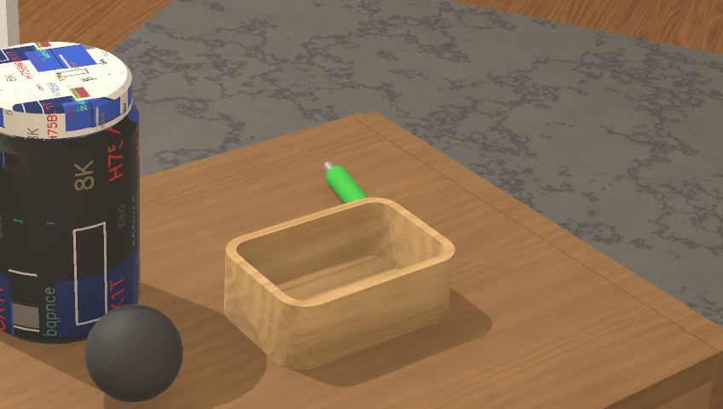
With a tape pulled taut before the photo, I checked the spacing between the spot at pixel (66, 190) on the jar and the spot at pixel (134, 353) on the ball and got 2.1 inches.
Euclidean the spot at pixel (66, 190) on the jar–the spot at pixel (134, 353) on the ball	2.1 inches.
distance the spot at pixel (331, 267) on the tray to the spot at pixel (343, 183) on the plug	2 inches.
